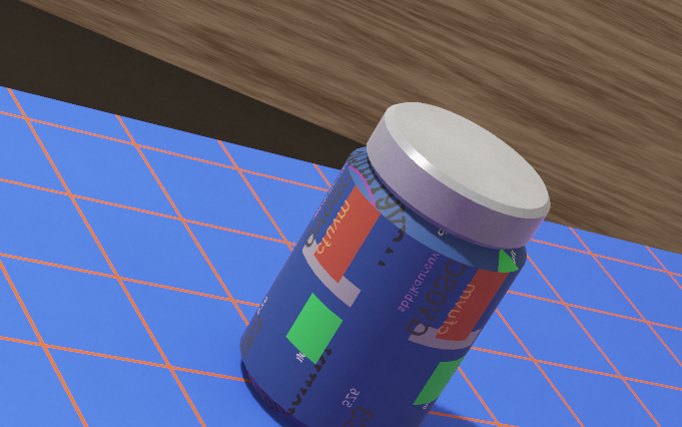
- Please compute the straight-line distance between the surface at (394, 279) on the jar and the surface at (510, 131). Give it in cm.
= 293.4
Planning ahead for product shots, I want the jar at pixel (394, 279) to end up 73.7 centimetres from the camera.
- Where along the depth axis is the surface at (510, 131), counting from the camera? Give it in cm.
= 363.2
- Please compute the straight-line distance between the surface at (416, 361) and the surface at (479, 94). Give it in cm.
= 288.2
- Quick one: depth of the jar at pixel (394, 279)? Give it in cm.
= 71
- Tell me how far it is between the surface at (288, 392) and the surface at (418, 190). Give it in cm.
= 7.5
